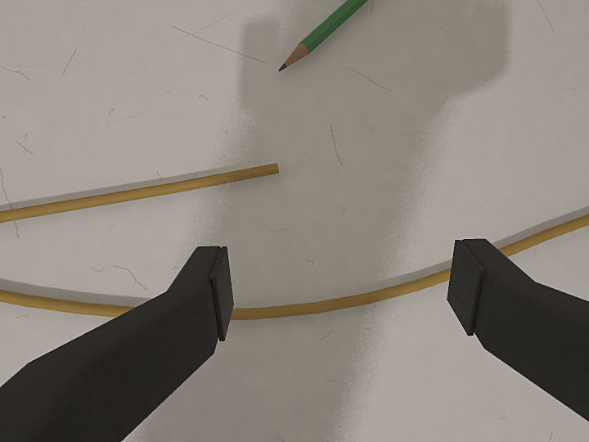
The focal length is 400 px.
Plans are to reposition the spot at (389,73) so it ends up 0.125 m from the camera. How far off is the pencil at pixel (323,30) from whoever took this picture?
0.215 m
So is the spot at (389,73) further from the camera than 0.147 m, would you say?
yes
